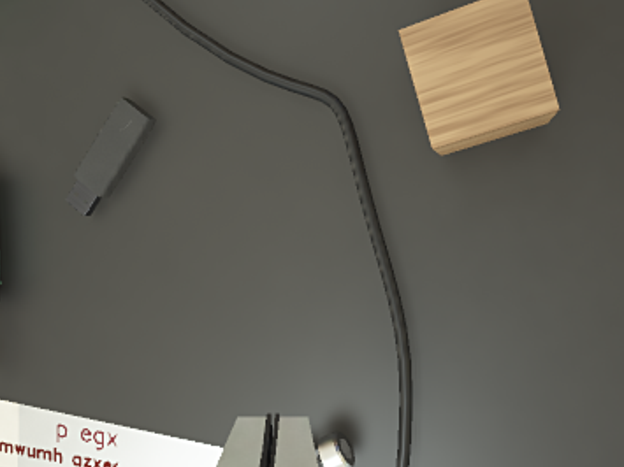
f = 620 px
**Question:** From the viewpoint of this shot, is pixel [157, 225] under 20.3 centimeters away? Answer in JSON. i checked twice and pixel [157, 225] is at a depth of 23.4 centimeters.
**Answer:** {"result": false}

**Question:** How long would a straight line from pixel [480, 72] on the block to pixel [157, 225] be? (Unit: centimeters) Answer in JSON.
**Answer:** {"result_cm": 13.1}

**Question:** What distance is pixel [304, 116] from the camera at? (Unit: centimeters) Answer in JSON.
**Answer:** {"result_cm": 21.5}

